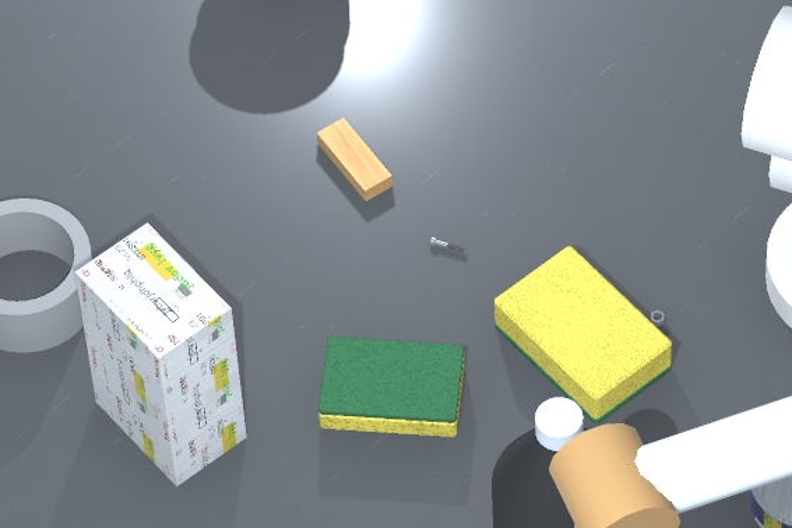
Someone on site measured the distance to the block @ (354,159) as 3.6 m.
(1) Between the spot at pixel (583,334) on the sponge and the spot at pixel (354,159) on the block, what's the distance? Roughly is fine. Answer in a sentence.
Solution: It comes to 0.2 m.
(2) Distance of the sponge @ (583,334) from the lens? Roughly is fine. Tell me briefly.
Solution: 3.5 m.
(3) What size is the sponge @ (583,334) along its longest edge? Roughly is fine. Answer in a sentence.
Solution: It's 0.1 m long.
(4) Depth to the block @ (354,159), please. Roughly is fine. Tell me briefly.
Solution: 3.6 m from the camera.
